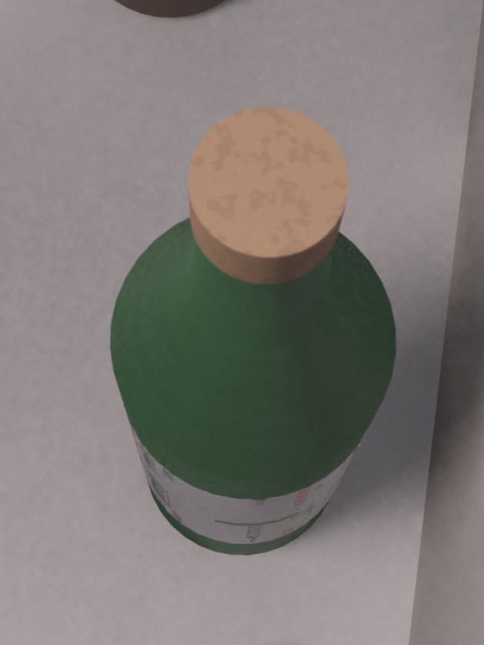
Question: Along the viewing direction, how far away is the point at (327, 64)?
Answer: around 0.596 m

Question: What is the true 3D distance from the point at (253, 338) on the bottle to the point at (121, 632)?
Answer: around 0.254 m

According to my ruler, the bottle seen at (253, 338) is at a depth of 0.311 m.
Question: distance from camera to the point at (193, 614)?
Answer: around 0.535 m

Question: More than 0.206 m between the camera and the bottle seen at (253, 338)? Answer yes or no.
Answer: yes

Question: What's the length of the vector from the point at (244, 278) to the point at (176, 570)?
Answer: around 0.288 m

